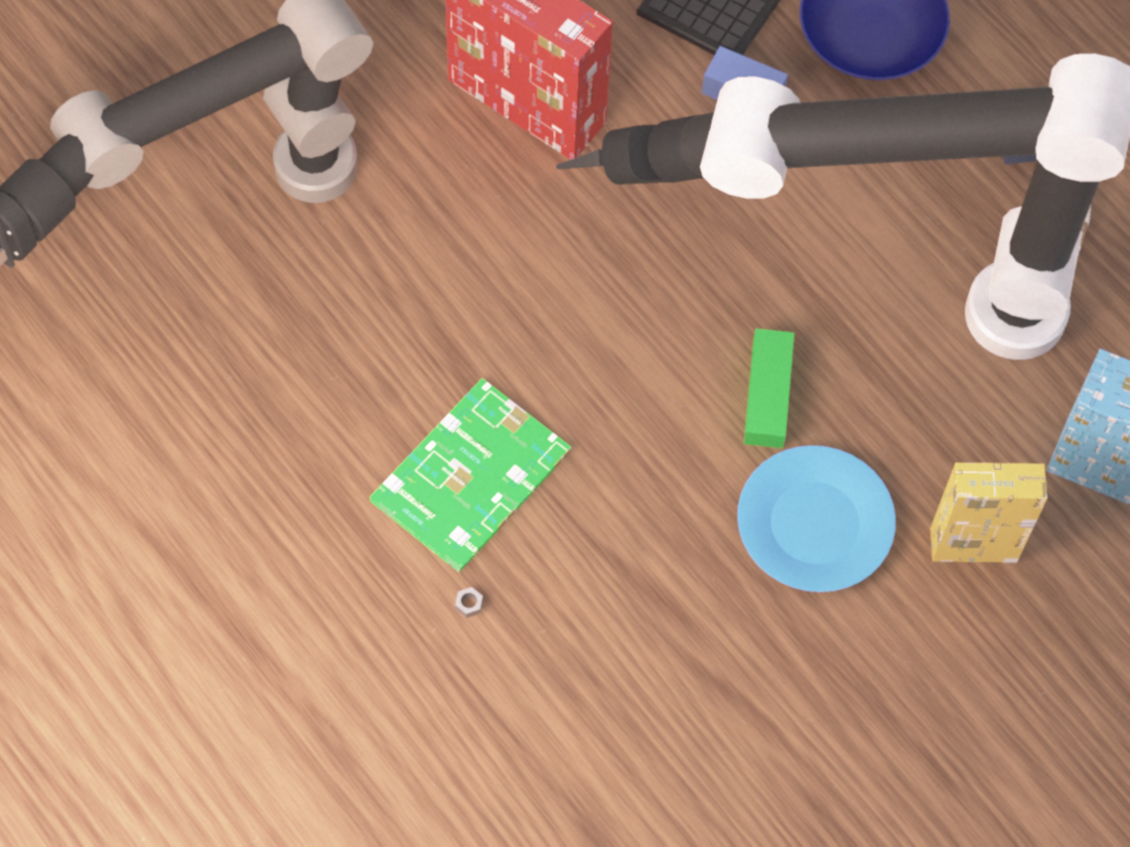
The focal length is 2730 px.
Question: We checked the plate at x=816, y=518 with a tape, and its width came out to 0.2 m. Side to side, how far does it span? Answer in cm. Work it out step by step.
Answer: Actual span = 20.0 cm (your figure)
There's nothing to calculate: the width is 20.0 cm.
